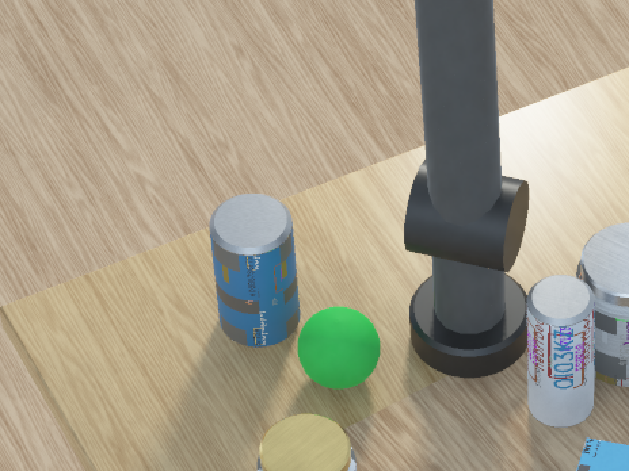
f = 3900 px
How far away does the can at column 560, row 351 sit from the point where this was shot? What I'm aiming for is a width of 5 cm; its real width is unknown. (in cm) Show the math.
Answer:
True span ≈ 5.2 cm
Edge pixels: (528, 351), (594, 351)
Apparent span = 594 − 528 = 66 px
Depth = focal length × true span / apparent span = 3900 × 5.2 / 66 = 307.3 cm
